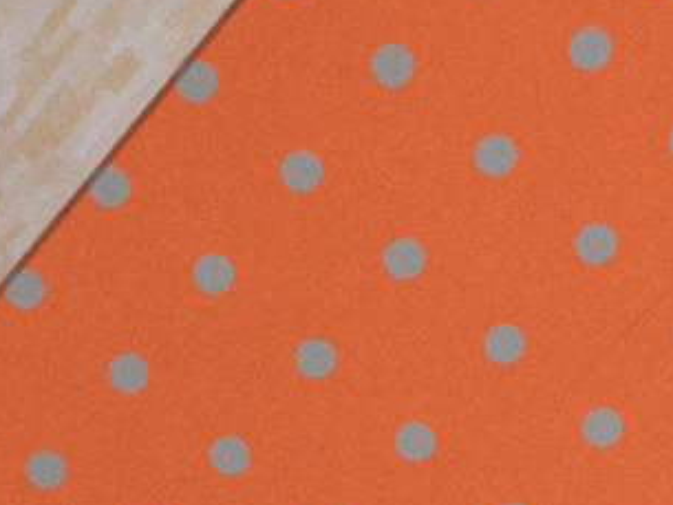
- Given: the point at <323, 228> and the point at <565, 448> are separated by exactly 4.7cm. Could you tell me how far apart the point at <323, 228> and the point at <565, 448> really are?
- 4.7cm
